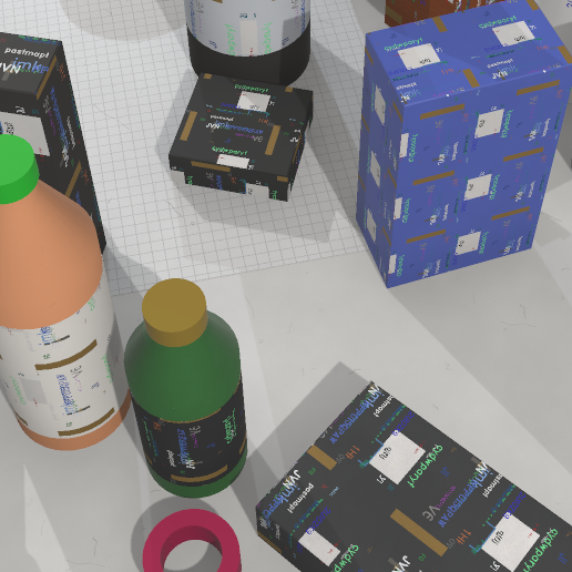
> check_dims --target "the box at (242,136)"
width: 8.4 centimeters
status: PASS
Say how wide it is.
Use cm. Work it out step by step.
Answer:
Physical span ~ 8.4 cm (as stated)
Answer: 8.4 cm
